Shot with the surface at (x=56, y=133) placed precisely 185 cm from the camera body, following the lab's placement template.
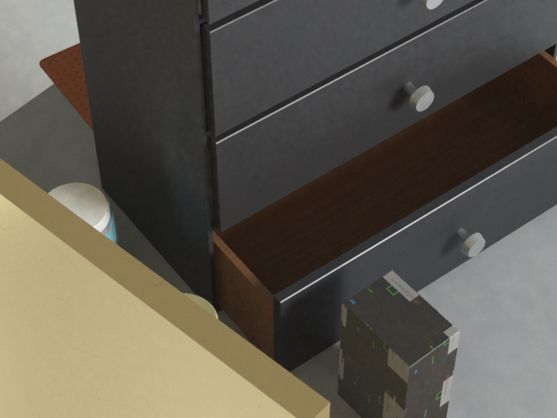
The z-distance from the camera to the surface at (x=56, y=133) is 185 cm.
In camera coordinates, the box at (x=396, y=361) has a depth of 142 cm.
